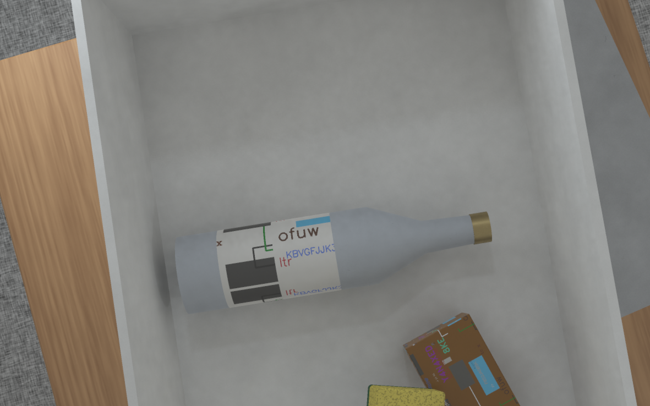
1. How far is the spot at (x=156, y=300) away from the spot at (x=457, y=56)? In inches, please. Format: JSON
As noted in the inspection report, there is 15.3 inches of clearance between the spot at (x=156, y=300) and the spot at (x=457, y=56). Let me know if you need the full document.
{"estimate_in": 15.3}
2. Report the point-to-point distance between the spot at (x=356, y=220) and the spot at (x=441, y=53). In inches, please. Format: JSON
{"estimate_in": 8.2}
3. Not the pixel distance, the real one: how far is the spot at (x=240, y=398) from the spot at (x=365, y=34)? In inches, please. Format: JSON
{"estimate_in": 15.3}
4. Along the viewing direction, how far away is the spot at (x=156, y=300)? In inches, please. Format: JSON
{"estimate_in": 39.6}
